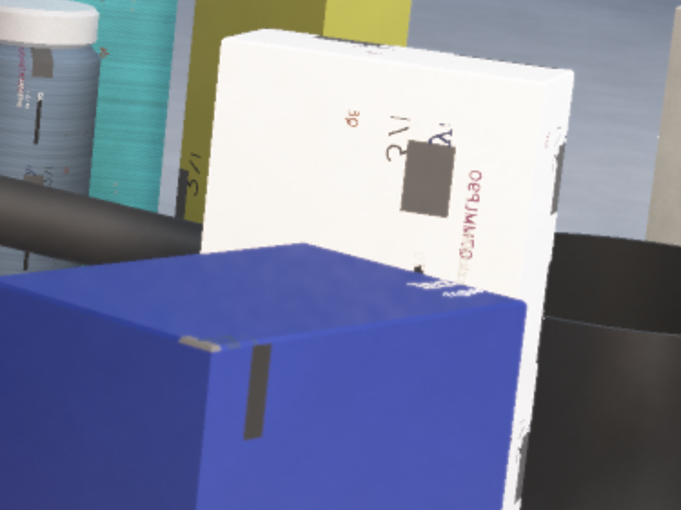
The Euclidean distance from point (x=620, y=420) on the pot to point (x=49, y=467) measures 15 inches.
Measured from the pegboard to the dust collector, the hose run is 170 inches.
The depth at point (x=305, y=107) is 30.2 inches.
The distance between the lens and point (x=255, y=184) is 30.5 inches.
